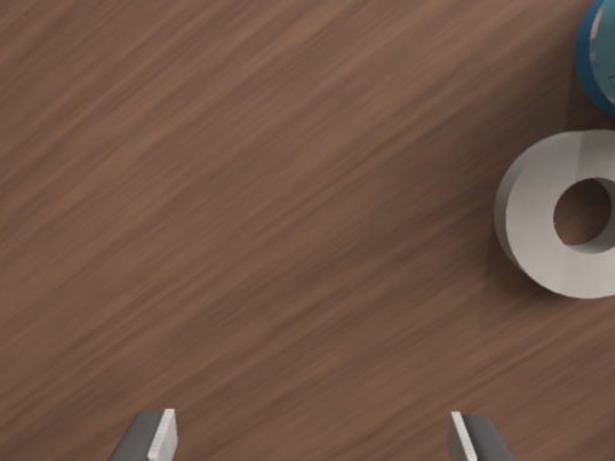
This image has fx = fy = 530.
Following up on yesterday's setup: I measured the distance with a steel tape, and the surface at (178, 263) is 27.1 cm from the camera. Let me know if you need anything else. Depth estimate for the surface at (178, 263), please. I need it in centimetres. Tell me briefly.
27.1 cm from the camera.

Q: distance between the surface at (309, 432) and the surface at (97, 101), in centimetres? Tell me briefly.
It comes to 20 cm.

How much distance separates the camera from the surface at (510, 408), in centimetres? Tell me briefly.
The camera is 26.9 cm from the surface at (510, 408).

